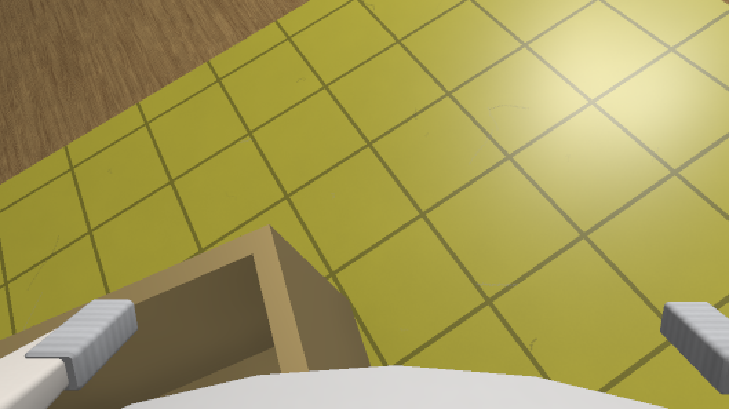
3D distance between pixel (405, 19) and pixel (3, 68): 2212 millimeters
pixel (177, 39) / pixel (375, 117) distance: 1738 millimeters
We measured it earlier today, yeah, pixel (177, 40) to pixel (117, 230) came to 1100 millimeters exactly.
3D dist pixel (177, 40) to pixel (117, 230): 1100 millimeters
